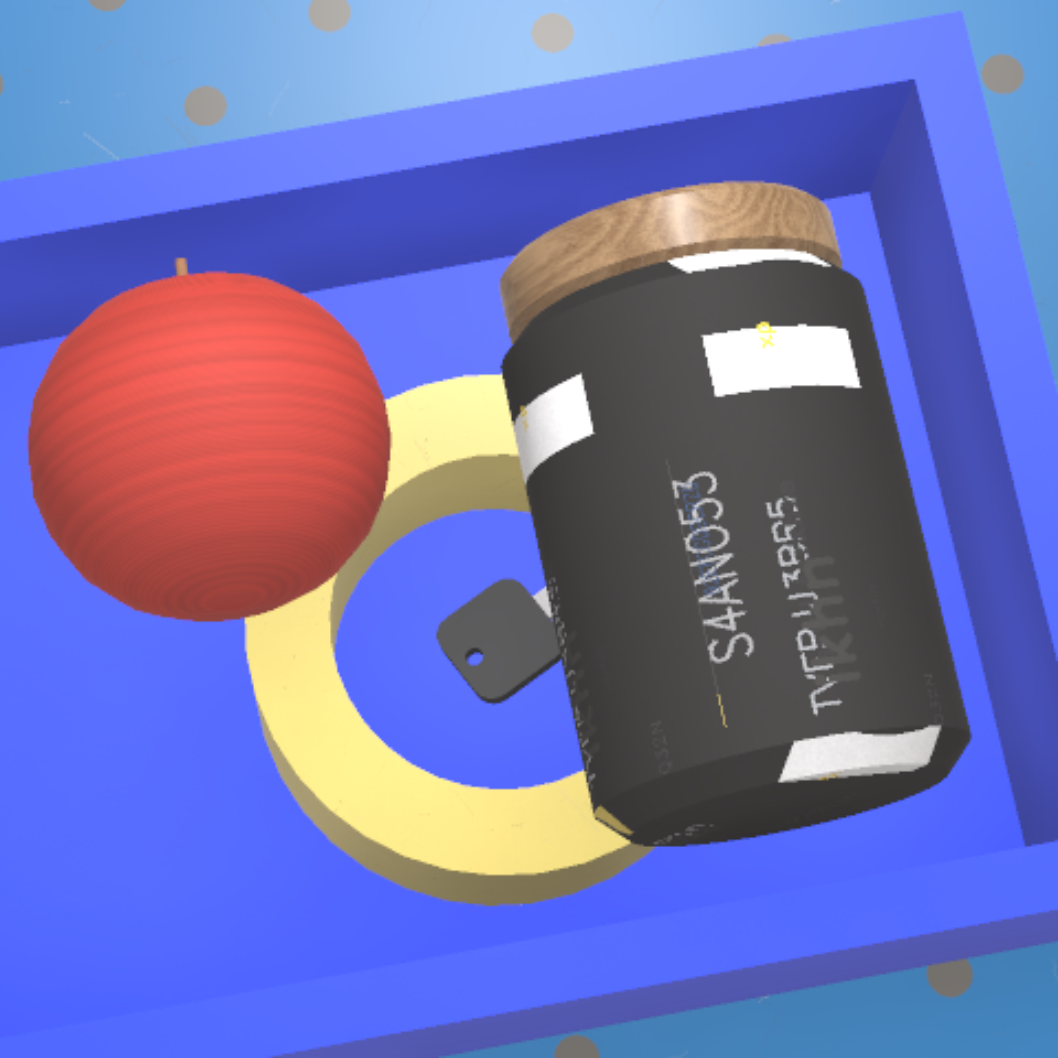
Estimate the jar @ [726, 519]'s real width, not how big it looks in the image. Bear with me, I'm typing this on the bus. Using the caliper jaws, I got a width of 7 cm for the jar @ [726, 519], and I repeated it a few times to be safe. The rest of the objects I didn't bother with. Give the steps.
Real size = 7.0 cm (your figure)
There's nothing to calculate: the width is 7.0 cm.
